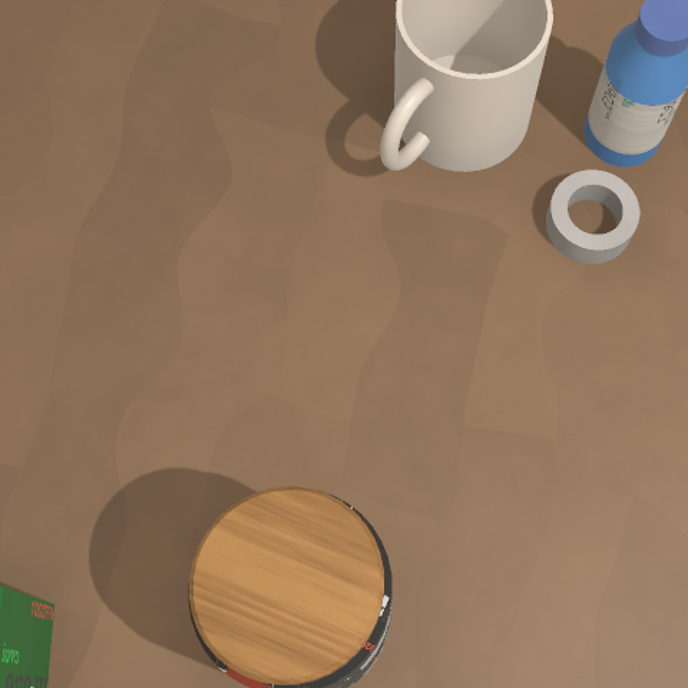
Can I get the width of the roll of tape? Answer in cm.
Approximately 5 cm
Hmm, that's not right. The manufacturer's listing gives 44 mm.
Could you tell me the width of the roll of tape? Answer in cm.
4.4 cm
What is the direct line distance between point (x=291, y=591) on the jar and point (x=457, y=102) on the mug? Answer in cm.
Approximately 24.2 cm
